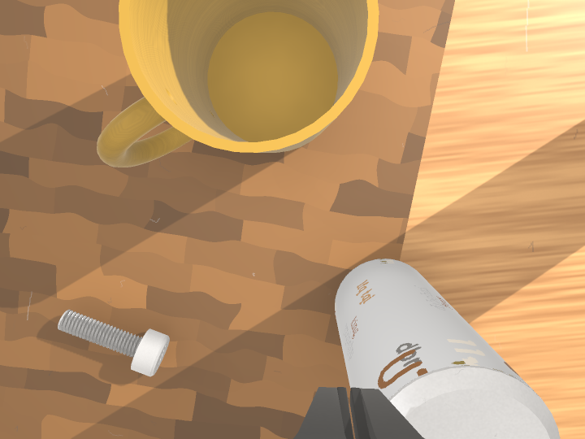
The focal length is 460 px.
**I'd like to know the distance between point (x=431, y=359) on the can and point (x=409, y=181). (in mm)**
132 millimeters.

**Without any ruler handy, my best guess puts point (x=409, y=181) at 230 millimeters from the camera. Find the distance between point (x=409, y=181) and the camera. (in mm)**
244 millimeters.

